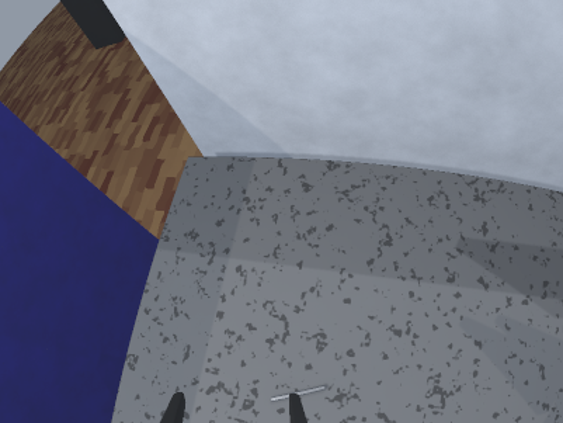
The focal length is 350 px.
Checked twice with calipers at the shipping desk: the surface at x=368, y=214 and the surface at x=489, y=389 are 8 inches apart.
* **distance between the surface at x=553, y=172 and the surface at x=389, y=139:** 9 inches
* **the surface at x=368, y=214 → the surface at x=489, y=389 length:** 8 inches
